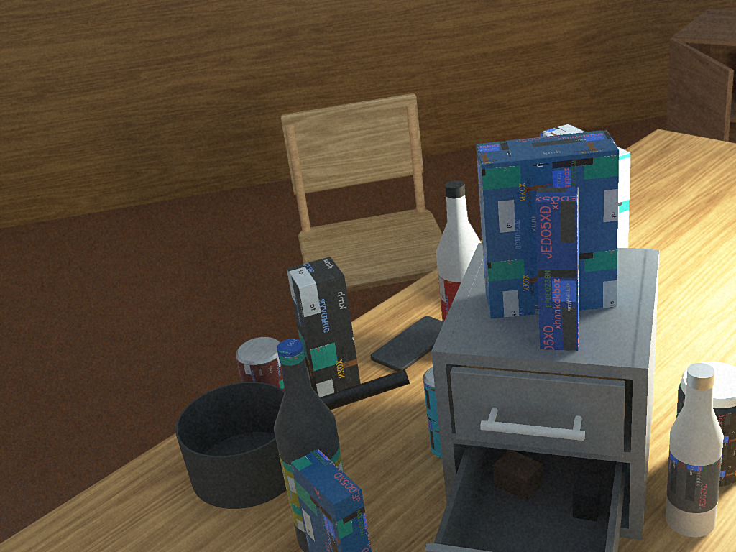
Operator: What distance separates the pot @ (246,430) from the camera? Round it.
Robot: 56 in.
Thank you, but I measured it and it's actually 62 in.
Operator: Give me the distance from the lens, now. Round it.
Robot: 62 in.
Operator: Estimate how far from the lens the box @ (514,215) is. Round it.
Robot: 47 in.
